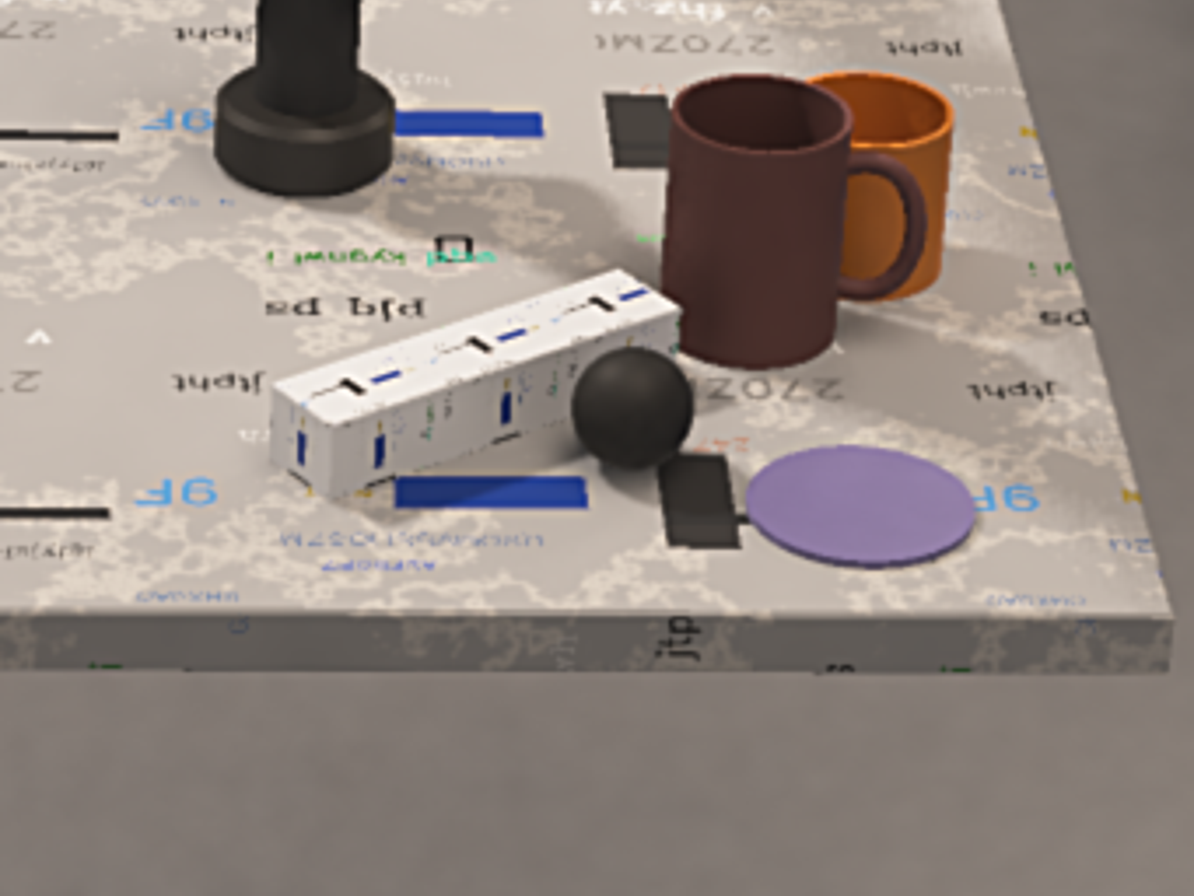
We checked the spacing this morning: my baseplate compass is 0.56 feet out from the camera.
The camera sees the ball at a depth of 8 feet.
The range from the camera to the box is 8 feet.
